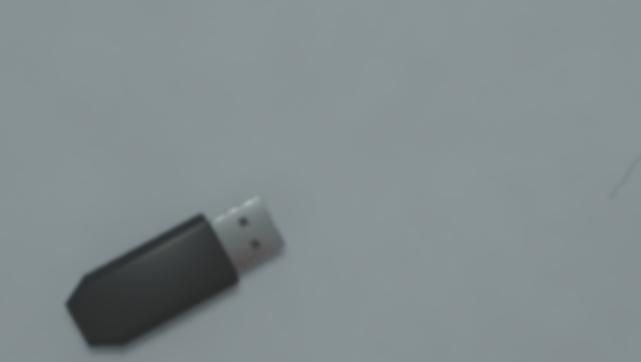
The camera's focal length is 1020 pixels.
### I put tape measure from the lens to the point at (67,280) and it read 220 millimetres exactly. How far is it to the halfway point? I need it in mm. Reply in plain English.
It works out to 110 millimetres.

